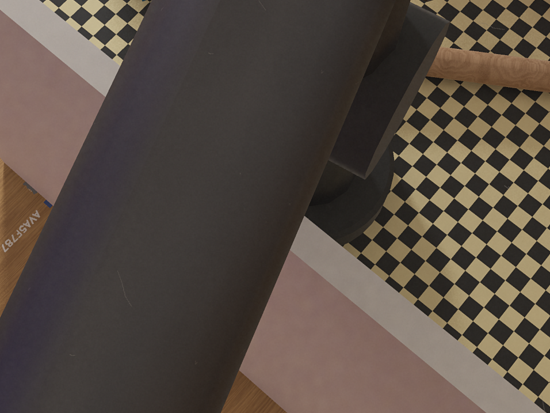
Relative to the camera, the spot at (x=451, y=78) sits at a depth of 27 inches.
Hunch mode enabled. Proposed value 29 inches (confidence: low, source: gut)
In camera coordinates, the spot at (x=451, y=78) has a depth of 27 inches.
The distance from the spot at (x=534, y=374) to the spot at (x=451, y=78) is 10 inches.
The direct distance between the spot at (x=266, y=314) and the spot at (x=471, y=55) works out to 10 inches.
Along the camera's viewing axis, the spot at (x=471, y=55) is 27 inches out.
